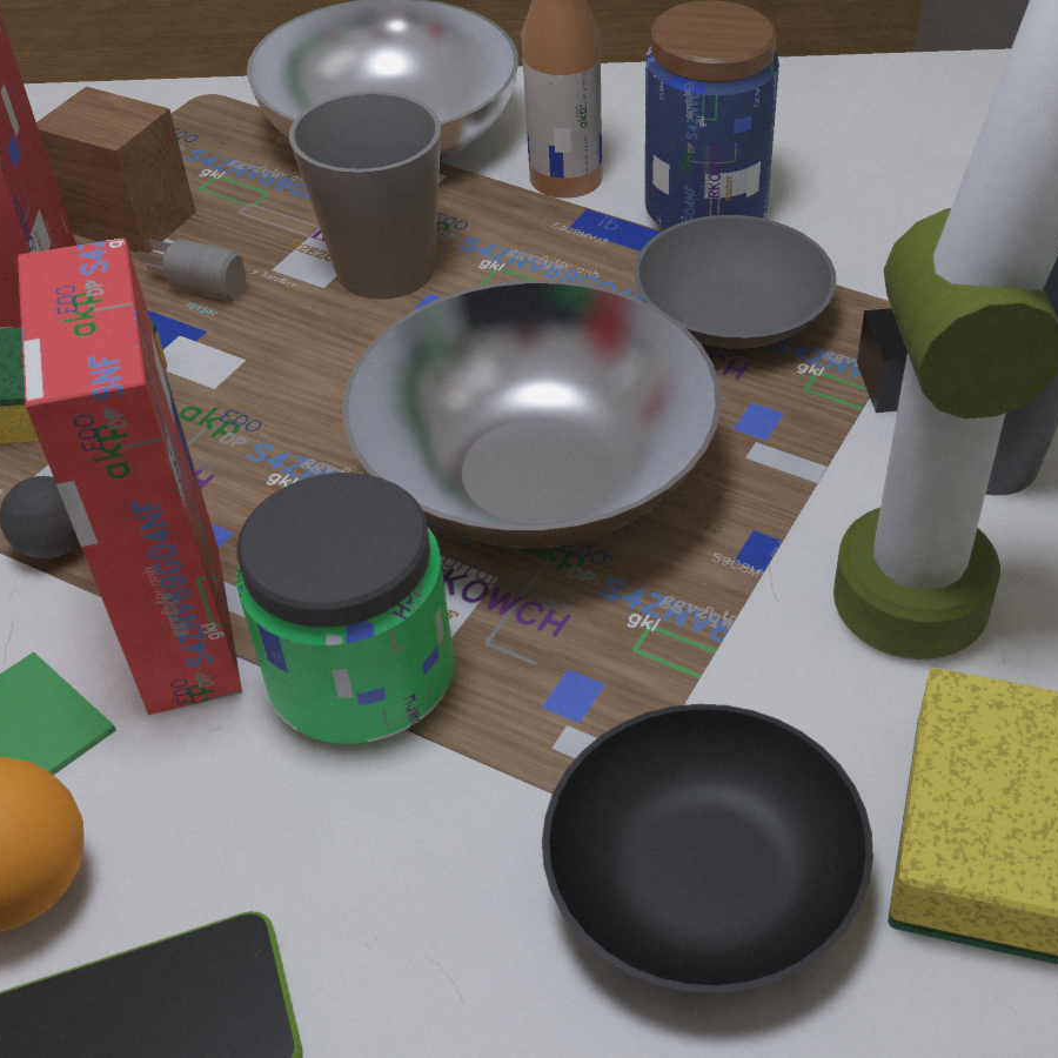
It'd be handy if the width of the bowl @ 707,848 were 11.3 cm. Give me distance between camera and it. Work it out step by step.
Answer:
Physical span: about 13.2 cm
Edge pixels: (542, 848), (872, 848)
Span in the image = 872 - 542 = 330 px
Focal length: about 1470 px
Depth = focal length * physical span / span in the image = 1470 * 13.2 / 330 = 58.8 cm
